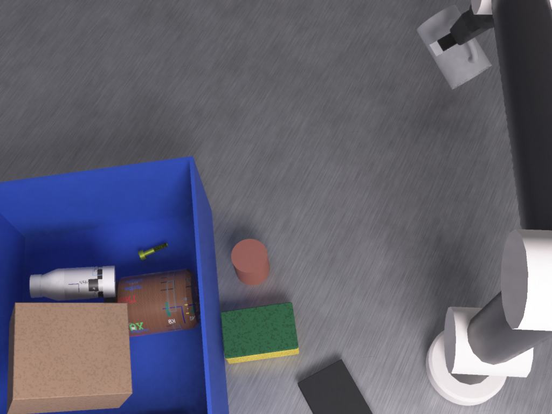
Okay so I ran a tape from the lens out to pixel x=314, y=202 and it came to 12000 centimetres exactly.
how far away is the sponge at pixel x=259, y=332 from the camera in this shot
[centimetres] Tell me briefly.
Maybe 91.4 centimetres.
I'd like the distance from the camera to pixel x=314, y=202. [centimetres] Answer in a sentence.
About 103.8 centimetres, going by the photo. Is 12000 centimetres a typo?
